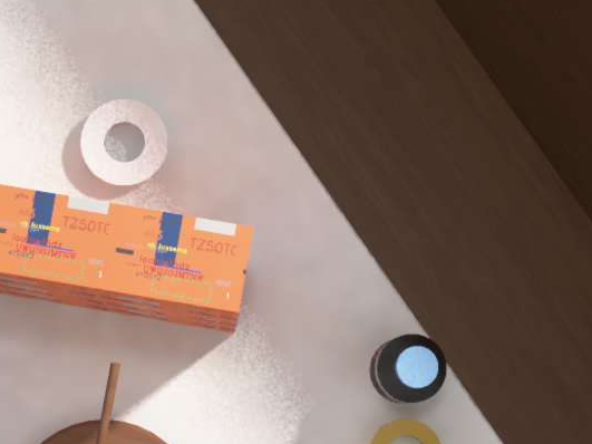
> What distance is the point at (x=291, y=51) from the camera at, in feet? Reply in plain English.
Its depth is about 7.7 feet.
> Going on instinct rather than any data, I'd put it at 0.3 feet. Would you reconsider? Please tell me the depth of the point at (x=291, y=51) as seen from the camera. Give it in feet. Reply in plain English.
About 7.7 feet.
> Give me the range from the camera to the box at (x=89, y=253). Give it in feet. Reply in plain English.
Its depth is about 4 feet.
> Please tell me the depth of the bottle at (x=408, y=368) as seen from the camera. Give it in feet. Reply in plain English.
Somewhere near 4.5 feet.
